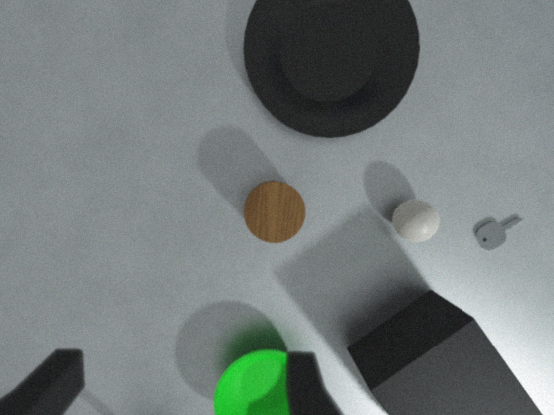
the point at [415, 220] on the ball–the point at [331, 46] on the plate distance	17.9 cm
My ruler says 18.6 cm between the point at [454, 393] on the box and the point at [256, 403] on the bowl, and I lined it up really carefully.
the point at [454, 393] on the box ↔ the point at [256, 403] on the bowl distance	18.6 cm
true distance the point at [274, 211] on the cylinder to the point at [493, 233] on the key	22.4 cm
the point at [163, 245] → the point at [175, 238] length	1.4 cm
